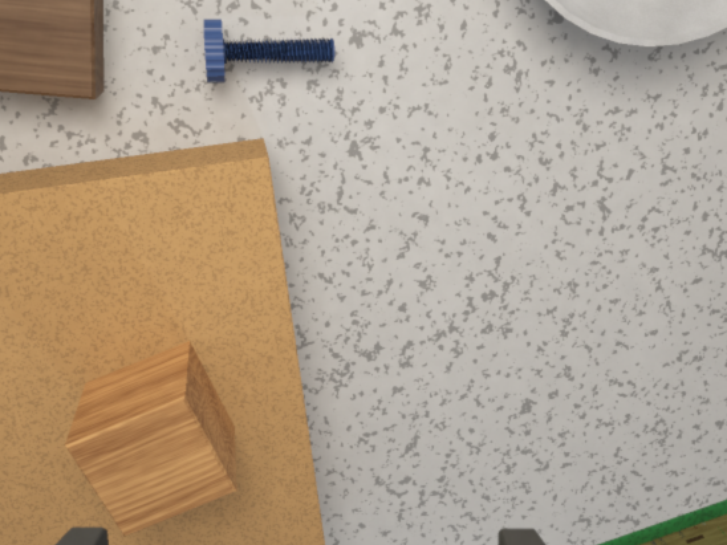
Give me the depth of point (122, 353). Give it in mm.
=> 358 millimetres.
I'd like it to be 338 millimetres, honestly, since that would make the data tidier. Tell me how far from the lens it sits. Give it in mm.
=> 358 millimetres.
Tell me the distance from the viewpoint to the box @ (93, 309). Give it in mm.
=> 347 millimetres.
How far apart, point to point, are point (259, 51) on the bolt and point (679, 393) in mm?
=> 351 millimetres.
